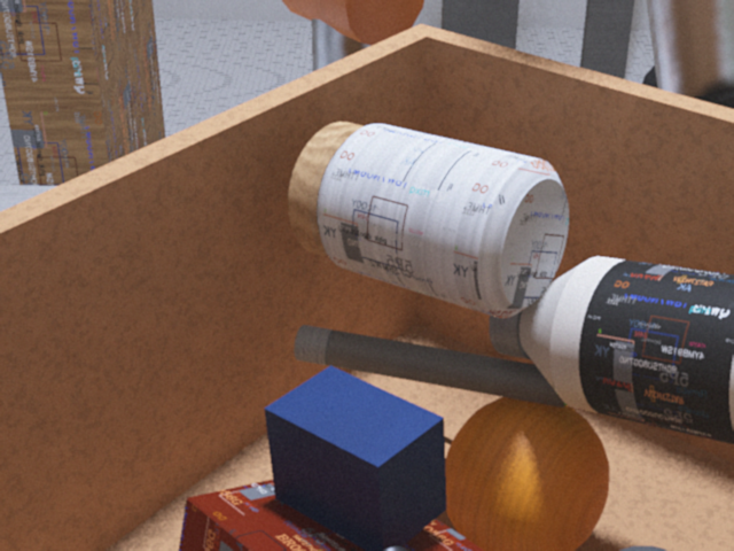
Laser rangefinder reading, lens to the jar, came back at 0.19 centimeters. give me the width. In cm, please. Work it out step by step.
0.19 centimeters can't be right, so I'll go by the picture.
Distance from the camera ≈ 44.6 cm
Edge pixels: (404, 287), (451, 139)
Size in pixels = √((451 - 404)² + (287 - 139)²) = 155 px
Focal length ≈ 1160 px
Physical size = distance from the camera · size in pixels / focal length = 44.6 · 155 / 1160 = 6.0 cm
